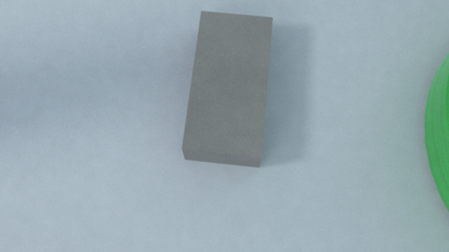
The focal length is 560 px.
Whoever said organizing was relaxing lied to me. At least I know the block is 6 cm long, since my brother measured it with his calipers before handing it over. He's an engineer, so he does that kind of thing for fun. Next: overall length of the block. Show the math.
Real size = 6.0 cm (given)
Answer: 6.0 cm
